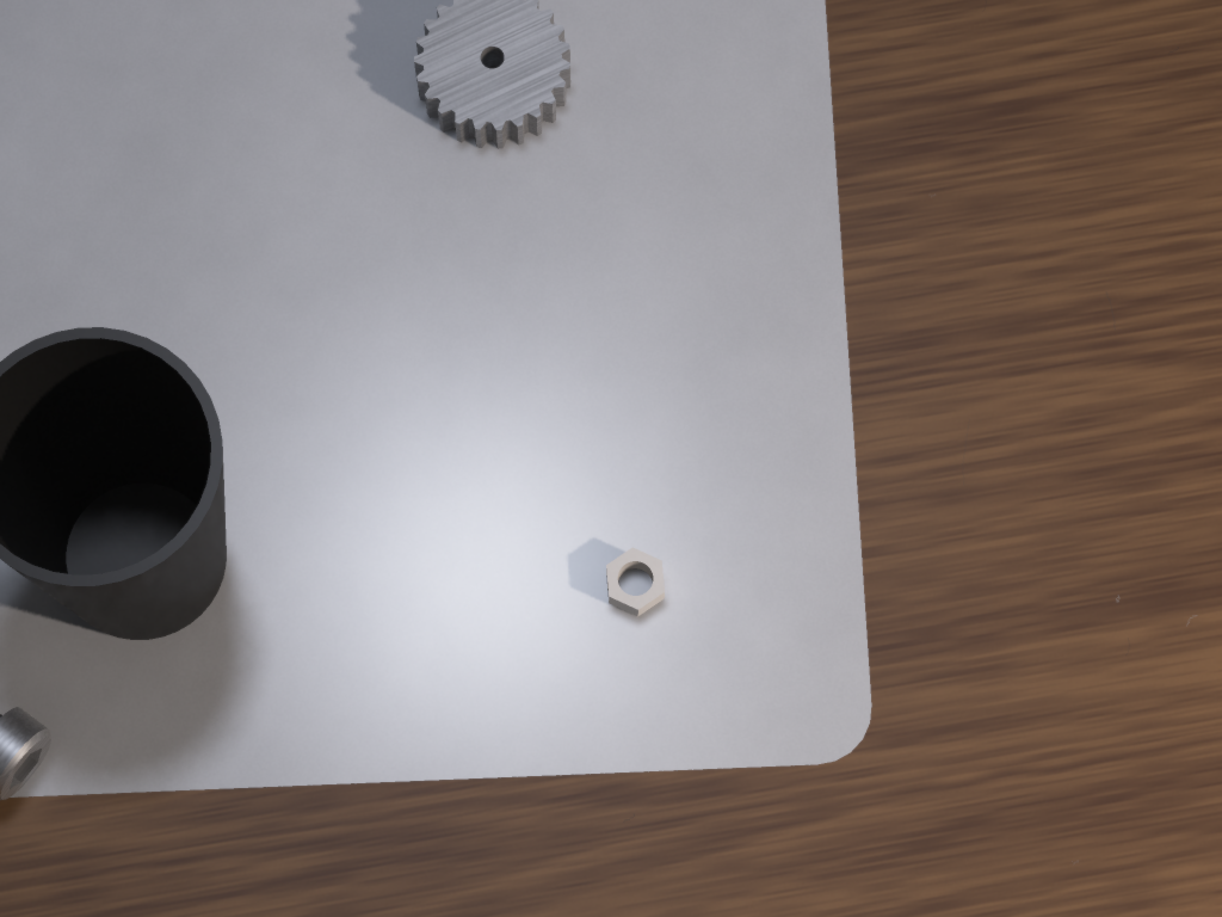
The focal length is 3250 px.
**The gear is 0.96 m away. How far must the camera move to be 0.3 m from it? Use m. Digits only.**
0.66

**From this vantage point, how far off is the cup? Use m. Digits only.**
0.93

